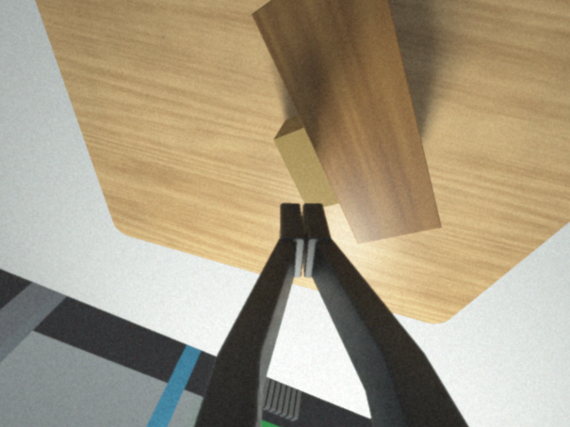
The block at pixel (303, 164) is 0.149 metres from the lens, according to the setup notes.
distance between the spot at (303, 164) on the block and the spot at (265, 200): 0.074 metres
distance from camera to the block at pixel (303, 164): 0.149 metres
